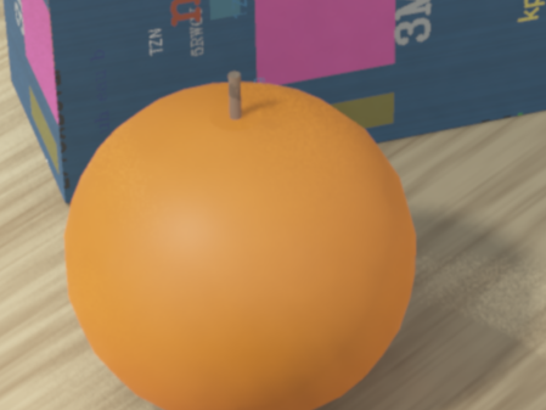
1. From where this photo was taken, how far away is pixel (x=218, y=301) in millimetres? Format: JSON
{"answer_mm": 471}
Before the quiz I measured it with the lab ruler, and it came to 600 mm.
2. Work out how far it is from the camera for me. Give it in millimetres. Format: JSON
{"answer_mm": 600}
